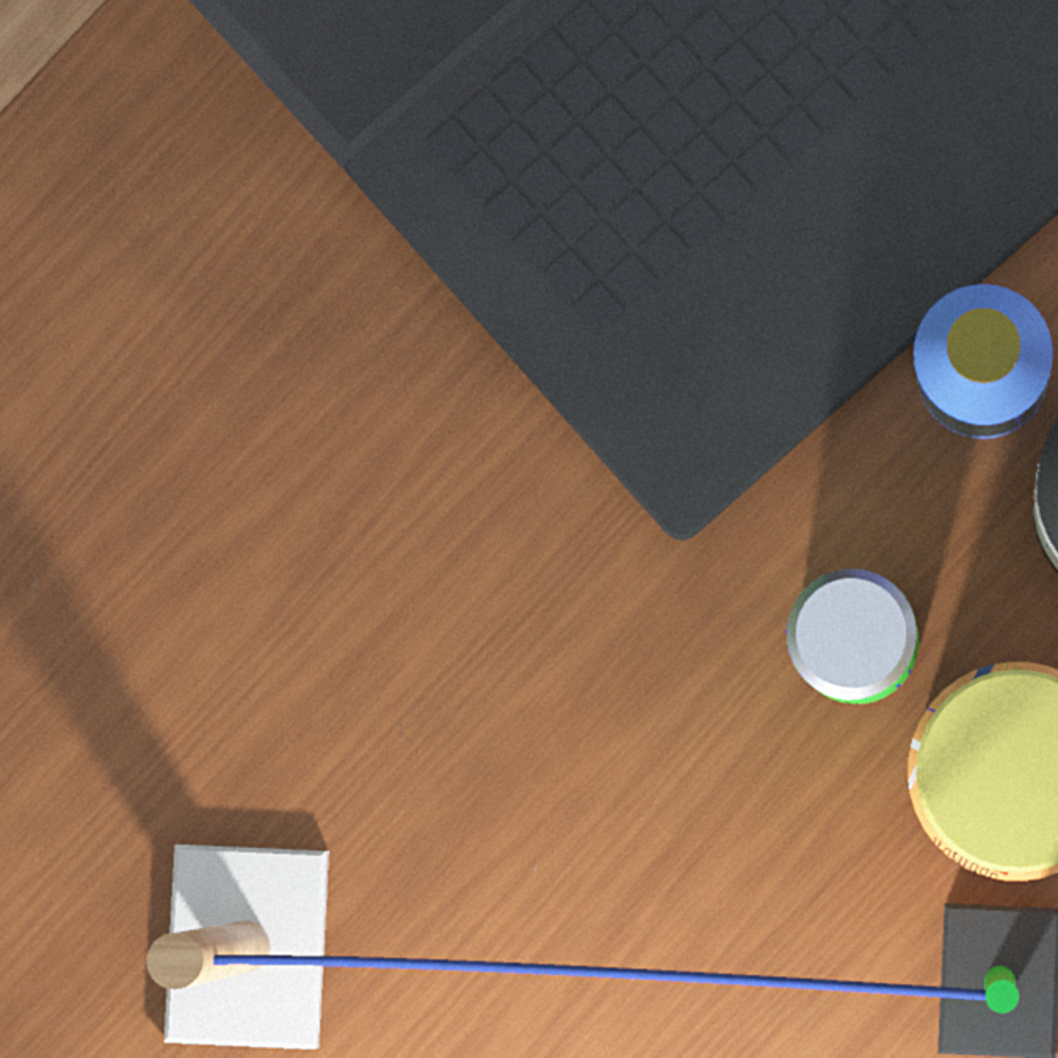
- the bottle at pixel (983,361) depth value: 246 cm
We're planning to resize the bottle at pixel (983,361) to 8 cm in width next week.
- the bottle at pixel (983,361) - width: 6 cm
